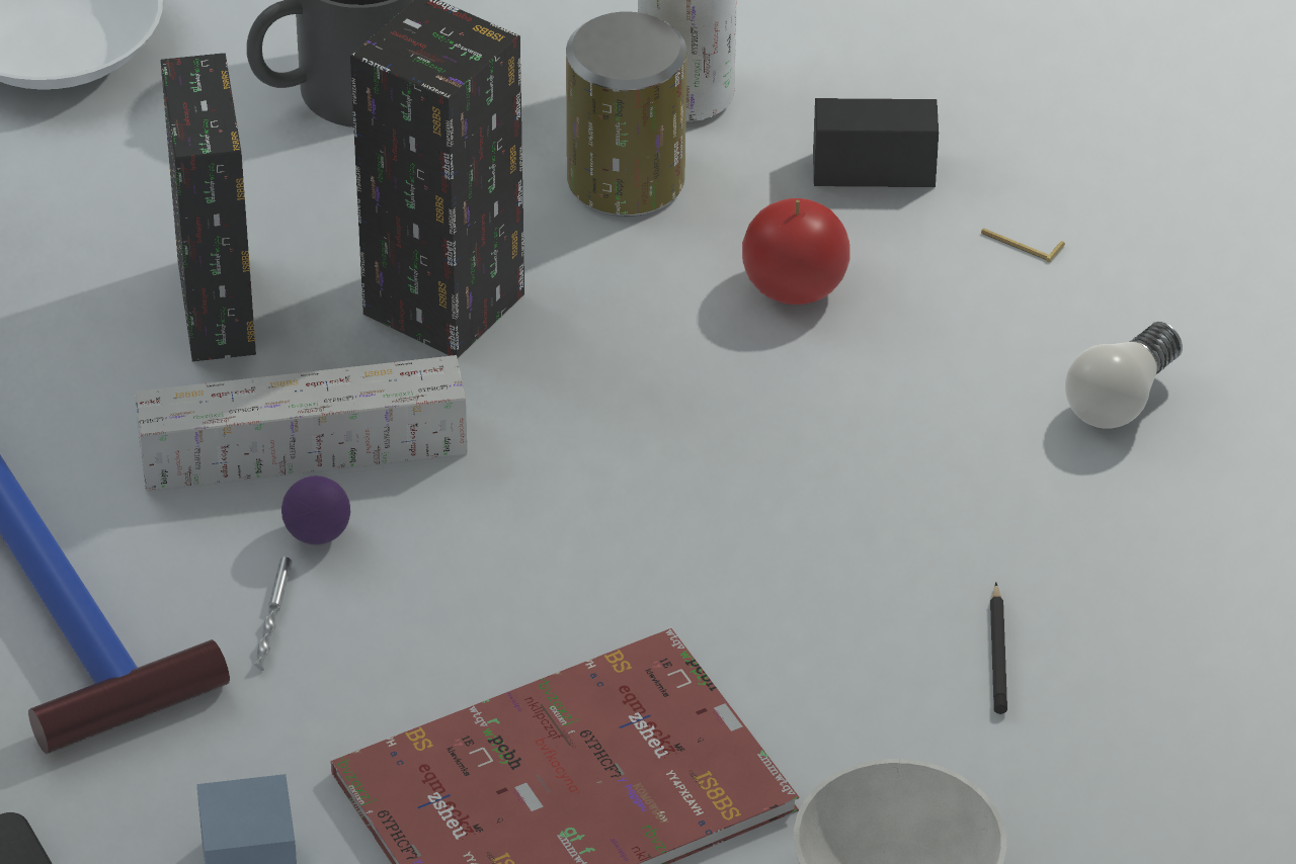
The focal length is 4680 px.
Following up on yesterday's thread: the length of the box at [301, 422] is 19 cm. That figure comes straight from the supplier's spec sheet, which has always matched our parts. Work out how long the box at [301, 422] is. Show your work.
Actual size = 19.0 cm (given)
Answer: 19.0 cm
